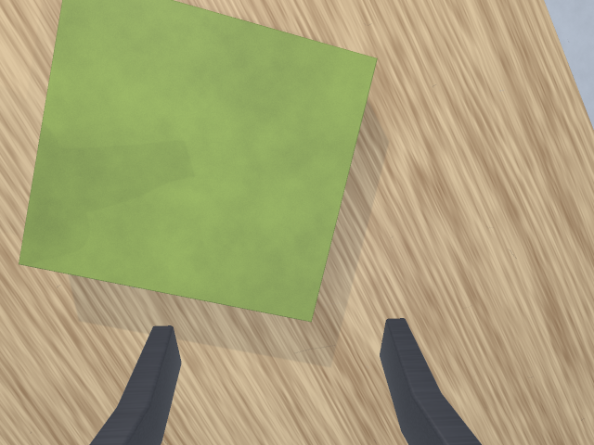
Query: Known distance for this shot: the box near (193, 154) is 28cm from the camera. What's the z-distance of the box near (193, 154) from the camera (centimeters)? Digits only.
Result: 28
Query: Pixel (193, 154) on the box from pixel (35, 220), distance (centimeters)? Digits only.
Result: 12.3
